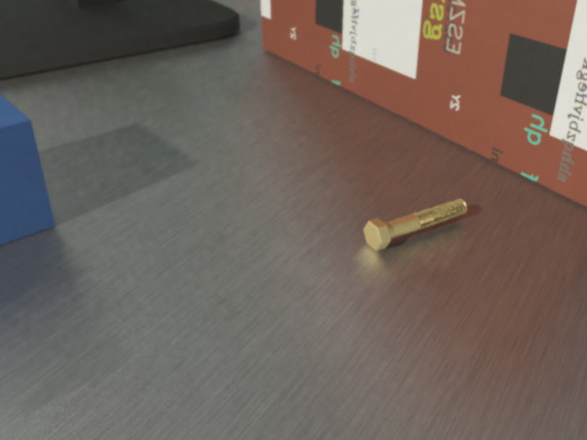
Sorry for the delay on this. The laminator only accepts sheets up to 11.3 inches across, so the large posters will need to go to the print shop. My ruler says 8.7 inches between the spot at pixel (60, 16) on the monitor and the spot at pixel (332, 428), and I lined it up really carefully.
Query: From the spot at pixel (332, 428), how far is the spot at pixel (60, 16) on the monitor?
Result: Straight line: 8.7 inches.
